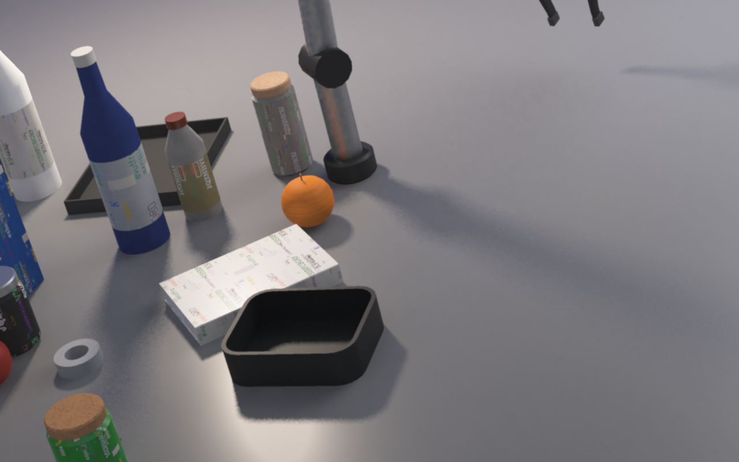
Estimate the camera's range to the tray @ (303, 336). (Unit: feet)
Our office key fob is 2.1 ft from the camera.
6.6

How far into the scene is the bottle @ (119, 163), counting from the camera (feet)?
7.3

